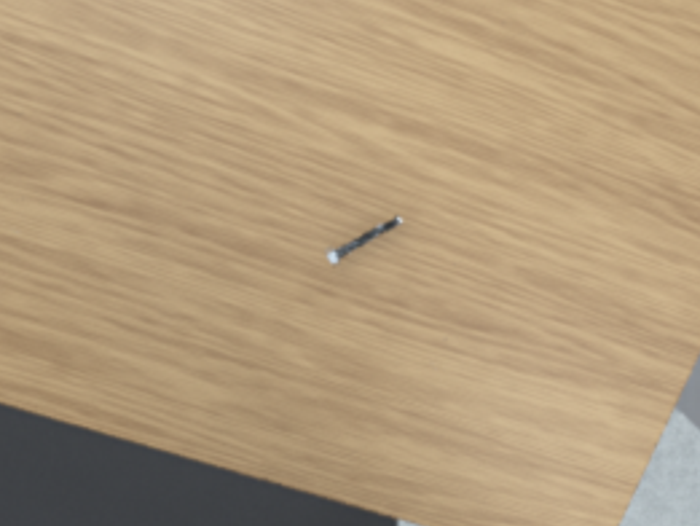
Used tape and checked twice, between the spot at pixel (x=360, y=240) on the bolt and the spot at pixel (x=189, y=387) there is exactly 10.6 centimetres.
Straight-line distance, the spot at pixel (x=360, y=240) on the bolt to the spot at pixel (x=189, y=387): 10.6 centimetres.
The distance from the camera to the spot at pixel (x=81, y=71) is 31.6 centimetres.
